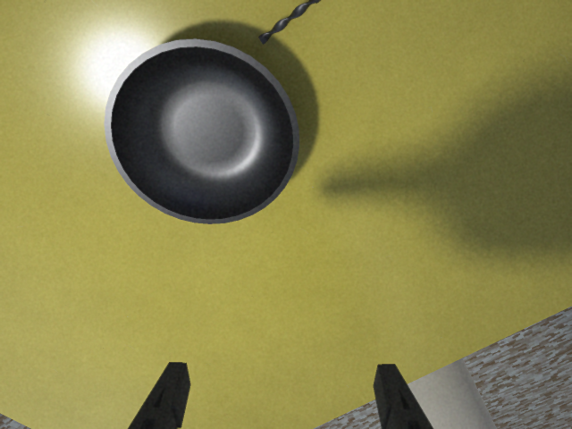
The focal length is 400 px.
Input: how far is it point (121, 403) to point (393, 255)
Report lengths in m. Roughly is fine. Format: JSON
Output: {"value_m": 0.25}
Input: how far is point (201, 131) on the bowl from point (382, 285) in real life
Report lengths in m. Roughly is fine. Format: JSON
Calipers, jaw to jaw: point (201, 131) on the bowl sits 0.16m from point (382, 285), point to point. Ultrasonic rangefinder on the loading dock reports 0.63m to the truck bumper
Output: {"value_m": 0.16}
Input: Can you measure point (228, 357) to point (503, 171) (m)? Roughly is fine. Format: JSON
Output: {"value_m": 0.23}
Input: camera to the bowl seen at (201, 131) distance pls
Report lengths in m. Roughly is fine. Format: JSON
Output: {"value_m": 0.22}
